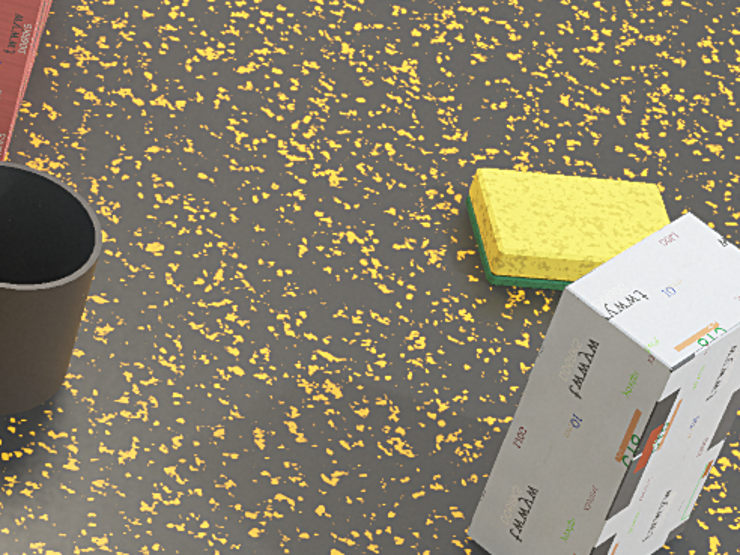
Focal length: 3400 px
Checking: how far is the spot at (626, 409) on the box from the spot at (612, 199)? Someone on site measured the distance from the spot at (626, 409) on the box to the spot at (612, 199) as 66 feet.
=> It looks closer to 1 foot, so I'd double-check that 66 feet.
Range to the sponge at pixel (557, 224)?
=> about 5.7 feet
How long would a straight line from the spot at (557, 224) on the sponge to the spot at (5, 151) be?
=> about 0.9 feet
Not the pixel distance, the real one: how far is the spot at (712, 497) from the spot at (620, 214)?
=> about 0.6 feet
